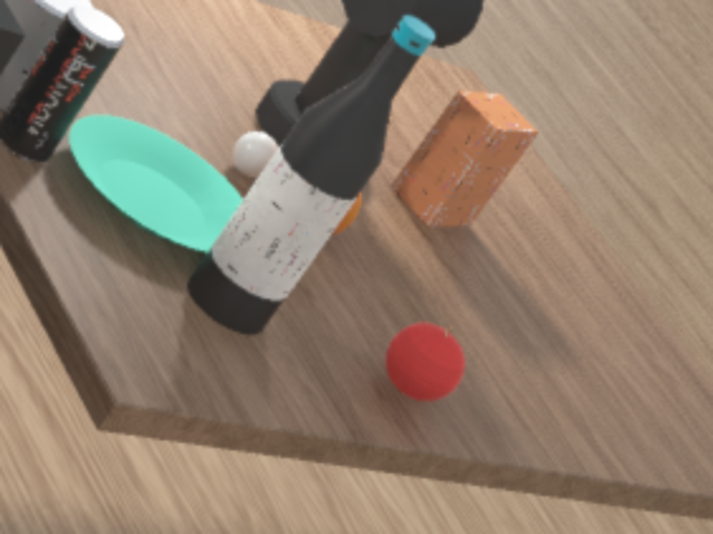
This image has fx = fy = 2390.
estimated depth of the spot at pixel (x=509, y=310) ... 2.4 m
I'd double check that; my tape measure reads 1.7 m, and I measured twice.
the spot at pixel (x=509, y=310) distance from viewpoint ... 1.7 m
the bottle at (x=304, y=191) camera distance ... 1.4 m
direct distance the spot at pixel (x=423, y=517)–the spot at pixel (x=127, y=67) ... 0.9 m
